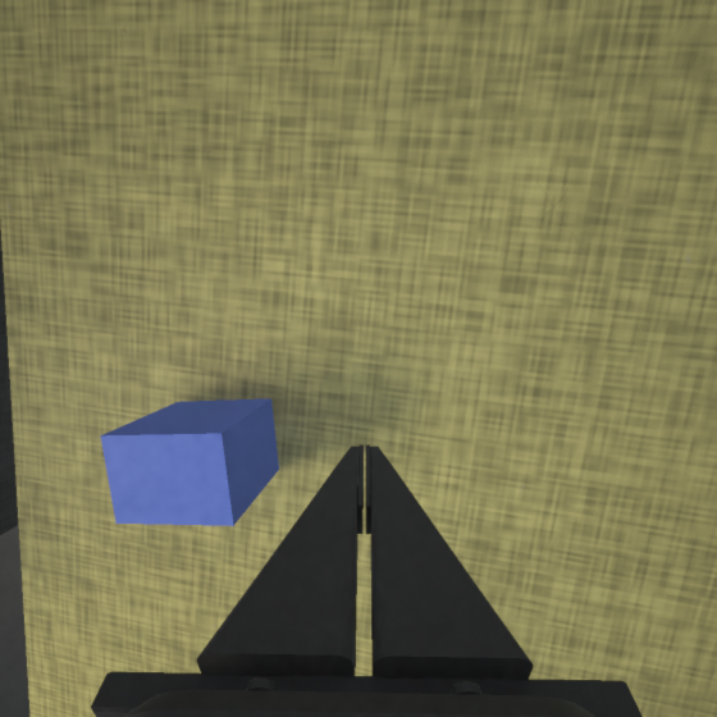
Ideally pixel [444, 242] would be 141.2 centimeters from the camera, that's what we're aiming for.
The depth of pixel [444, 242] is 20.4 centimeters.
